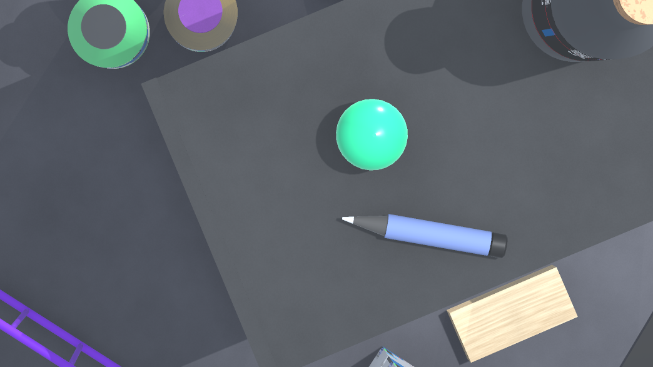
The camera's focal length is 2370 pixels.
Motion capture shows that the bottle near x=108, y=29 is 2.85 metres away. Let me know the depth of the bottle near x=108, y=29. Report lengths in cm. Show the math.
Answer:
Distance from the camera = 285.0 cm (as stated)
So the depth is 285.0 cm.
